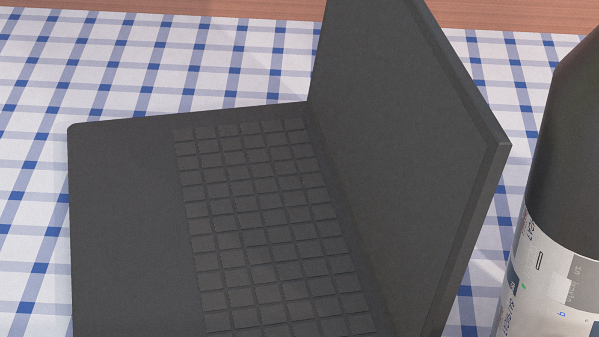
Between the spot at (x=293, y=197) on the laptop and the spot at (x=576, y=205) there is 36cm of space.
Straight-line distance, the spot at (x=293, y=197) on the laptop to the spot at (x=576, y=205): 36cm.
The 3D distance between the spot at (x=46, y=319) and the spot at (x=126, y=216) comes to 12.5cm.
